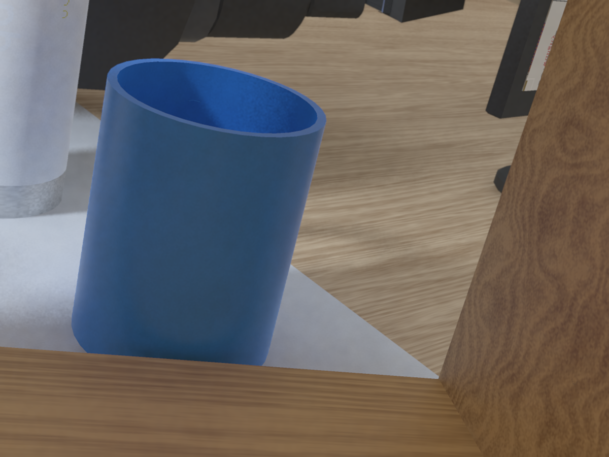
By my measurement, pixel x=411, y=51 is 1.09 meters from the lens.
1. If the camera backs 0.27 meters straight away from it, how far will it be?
That would be 1.36 meters.
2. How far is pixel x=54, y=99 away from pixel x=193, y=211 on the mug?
I get 0.157 meters.
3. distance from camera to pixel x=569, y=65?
The camera is 0.327 meters from pixel x=569, y=65.
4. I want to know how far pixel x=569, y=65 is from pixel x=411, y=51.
I get 0.778 meters.
